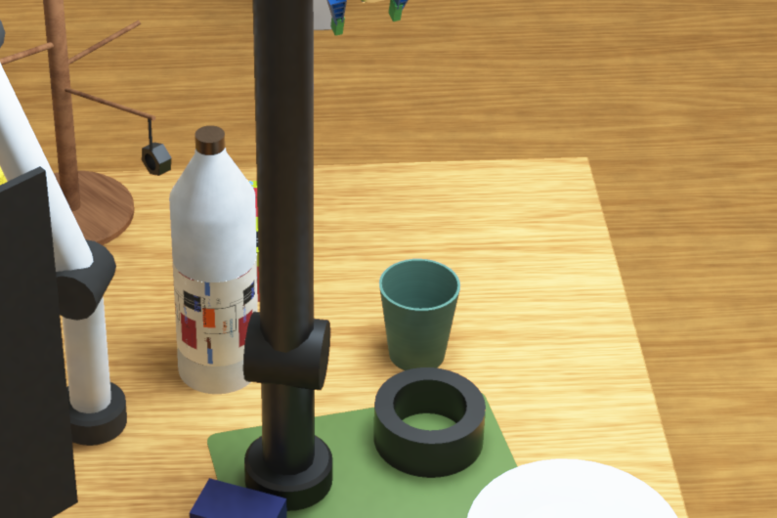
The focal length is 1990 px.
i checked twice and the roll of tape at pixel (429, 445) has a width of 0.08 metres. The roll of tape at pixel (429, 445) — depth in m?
about 1.44 metres
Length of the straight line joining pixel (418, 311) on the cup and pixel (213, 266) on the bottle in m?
about 0.16 metres
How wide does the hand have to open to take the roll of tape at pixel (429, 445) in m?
0.08 metres
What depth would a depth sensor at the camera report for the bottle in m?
about 1.47 metres
